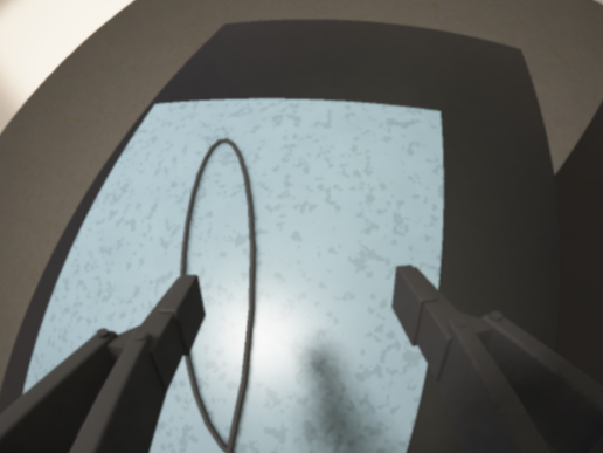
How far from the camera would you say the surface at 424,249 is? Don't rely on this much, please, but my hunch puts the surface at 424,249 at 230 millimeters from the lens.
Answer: 247 millimeters
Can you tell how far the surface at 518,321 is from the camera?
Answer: 204 millimeters
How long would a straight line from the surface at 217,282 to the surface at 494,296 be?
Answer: 244 millimeters
